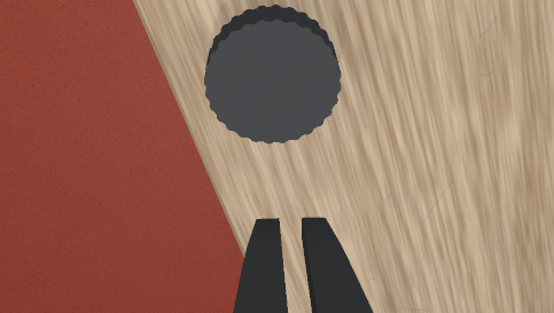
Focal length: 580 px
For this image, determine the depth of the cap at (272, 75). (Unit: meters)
0.214m.
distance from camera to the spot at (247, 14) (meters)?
0.212m, roughly.
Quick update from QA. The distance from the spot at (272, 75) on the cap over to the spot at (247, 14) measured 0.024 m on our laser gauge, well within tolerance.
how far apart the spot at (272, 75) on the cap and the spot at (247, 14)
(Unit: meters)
I get 0.024m.
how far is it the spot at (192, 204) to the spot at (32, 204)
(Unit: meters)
0.299m
